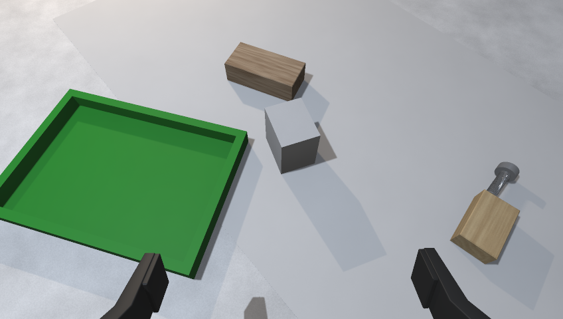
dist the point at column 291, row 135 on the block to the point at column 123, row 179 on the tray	5.5 inches
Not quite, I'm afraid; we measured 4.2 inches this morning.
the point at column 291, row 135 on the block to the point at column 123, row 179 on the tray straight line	4.2 inches
